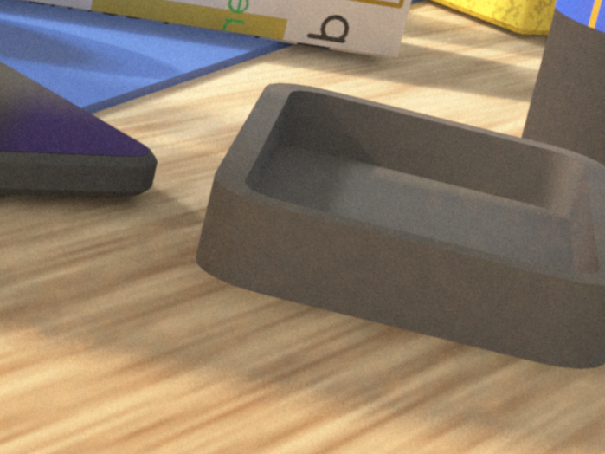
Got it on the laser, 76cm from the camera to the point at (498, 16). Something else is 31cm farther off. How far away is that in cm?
107cm
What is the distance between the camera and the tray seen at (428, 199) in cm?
~50.1cm
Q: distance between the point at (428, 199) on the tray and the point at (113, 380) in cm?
~16cm
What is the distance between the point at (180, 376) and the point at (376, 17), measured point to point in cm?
~30.2cm
